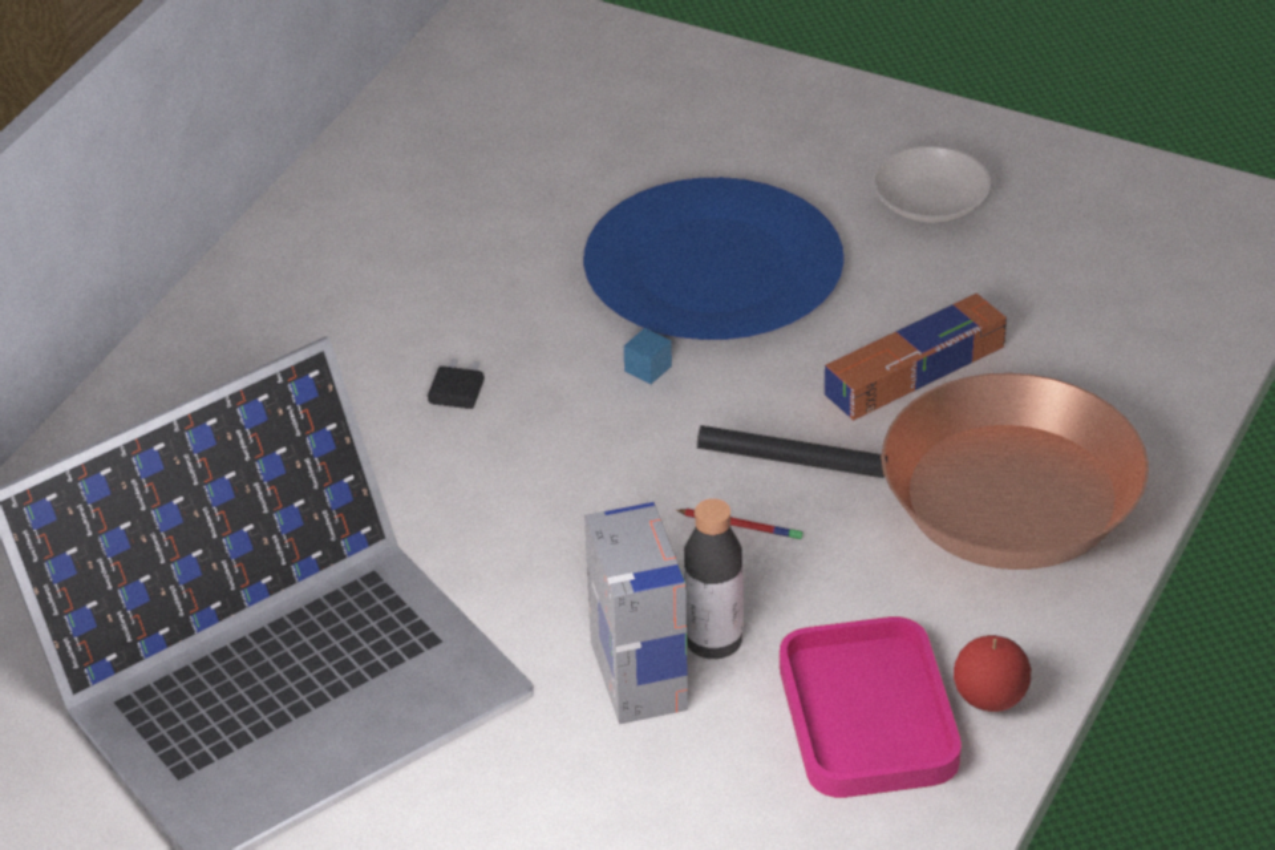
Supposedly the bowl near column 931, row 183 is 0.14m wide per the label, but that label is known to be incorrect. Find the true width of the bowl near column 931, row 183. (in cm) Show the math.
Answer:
Distance from the camera: about 308.8 cm
Opposite edges: (873, 183), (990, 183)
Size in pixels = 990 - 873 = 117 px
Focal length: about 3040 px
Actual size = distance from the camera * size in pixels / focal length = 308.8 * 117 / 3040 = 11.9 cm
